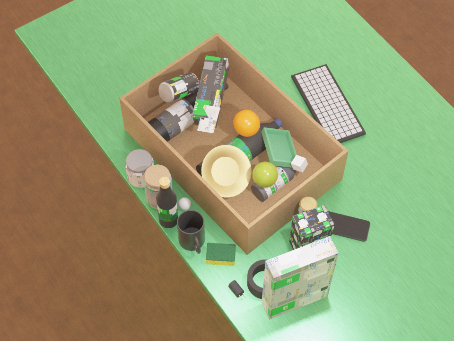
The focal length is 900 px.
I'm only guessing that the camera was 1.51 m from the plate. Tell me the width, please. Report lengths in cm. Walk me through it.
Depth ≈ 274.1 cm
Edges: (209, 151), (245, 187)
Size in the image = √((245 - 209)² + (187 - 151)²) = 51 px
True size = depth × size in the image / focal length = 274.1 × 51 / 900 = 15.5 cm
